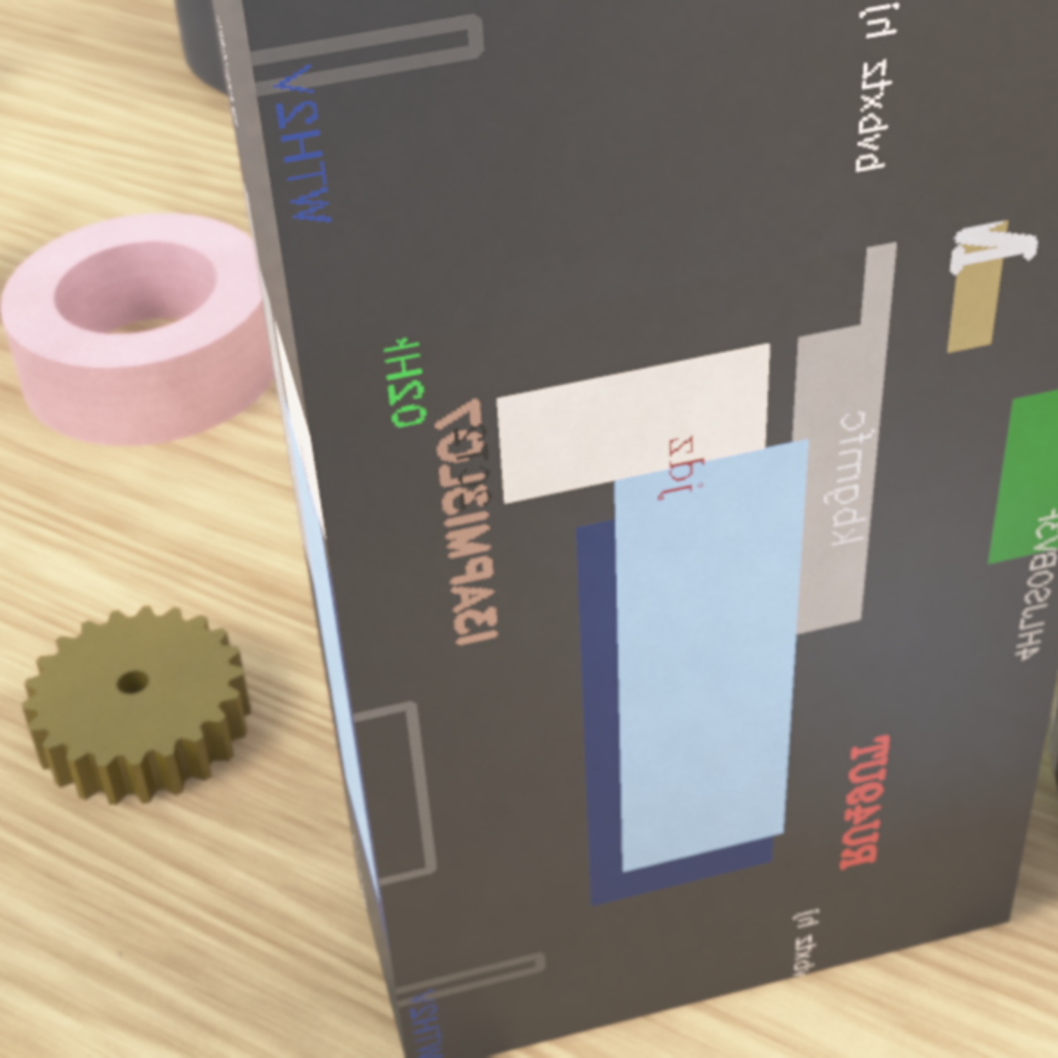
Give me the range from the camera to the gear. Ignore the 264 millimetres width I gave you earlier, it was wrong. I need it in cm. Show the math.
True size ≈ 3.5 cm
Edges: (31, 734), (244, 675)
Apparent size = √((244 − 31)² + (734 − 675)²) = 221 px
Focal length ≈ 1940 px
Depth = focal length × true size / apparent size = 1940 × 3.5 / 221 = 30.7 cm
